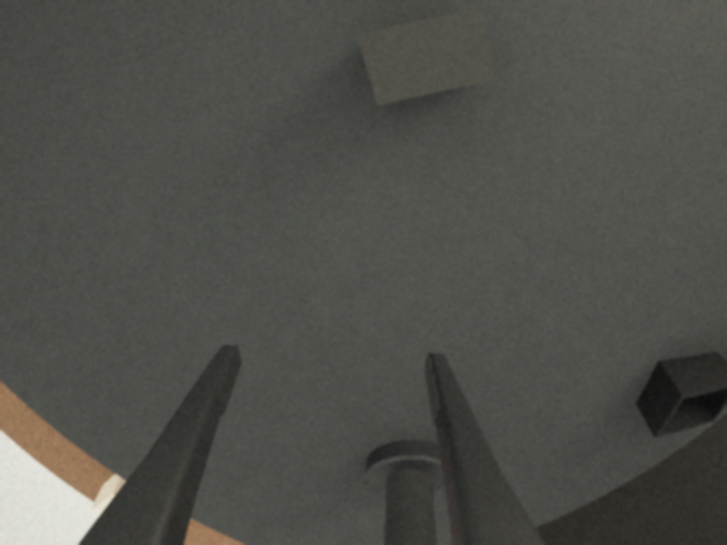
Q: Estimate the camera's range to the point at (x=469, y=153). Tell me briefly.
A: 211 millimetres from the camera.
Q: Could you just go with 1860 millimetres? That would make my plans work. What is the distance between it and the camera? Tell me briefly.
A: Approximately 211 millimetres.
